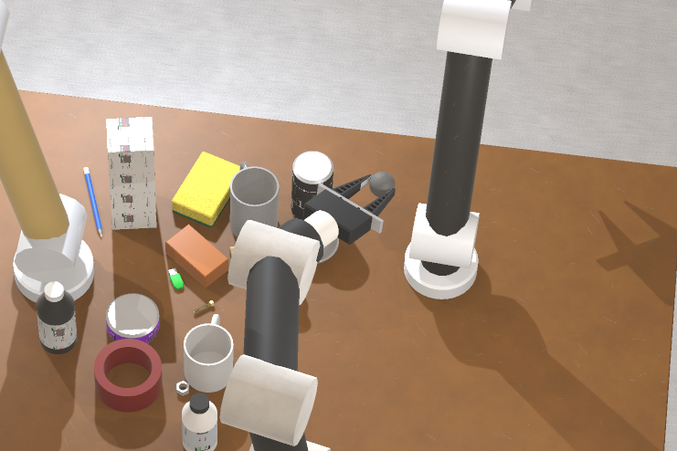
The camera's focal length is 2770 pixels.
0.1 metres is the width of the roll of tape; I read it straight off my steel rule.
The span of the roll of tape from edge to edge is 0.1 metres.
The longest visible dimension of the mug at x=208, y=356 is 0.1 metres.
